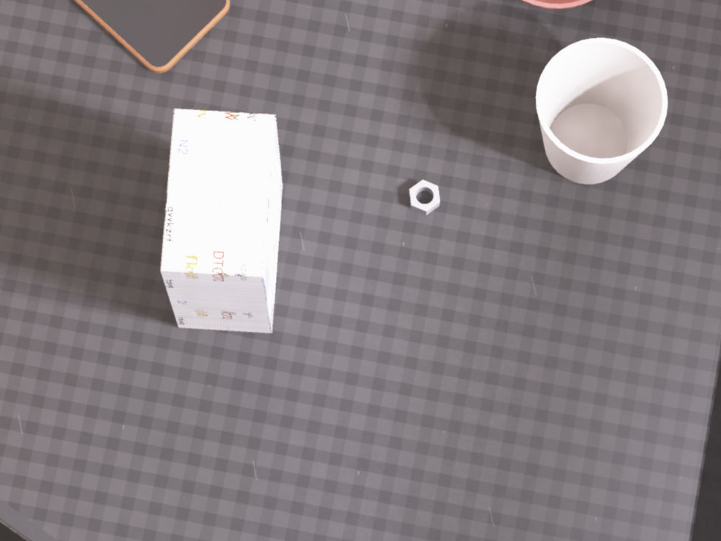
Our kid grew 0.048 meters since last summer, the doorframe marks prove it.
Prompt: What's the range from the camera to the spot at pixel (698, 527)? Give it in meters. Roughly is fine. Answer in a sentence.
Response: Seen from the camera, the spot at pixel (698, 527) lies at a depth of 2.2 meters.

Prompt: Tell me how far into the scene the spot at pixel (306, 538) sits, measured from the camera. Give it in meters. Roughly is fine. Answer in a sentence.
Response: The z-distance from the camera to the spot at pixel (306, 538) is 1.6 meters.

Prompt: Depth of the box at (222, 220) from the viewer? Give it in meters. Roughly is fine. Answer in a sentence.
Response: The camera is separated from the box at (222, 220) by 1.5 meters.

